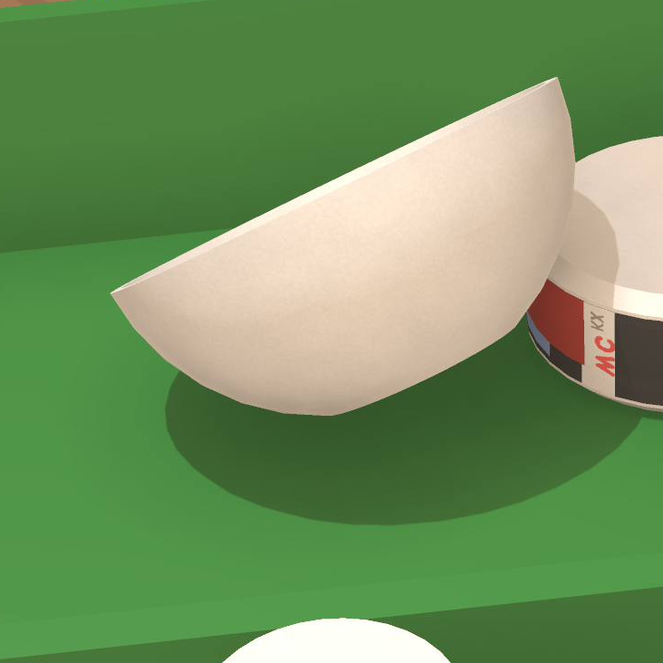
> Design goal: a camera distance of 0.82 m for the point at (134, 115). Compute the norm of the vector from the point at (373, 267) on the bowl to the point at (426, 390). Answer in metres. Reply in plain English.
Straight-line distance, the point at (373, 267) on the bowl to the point at (426, 390): 0.09 m.
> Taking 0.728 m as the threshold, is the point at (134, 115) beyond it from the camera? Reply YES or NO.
NO
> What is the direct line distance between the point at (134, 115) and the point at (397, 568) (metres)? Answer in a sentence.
The point at (134, 115) and the point at (397, 568) are 0.169 m apart.
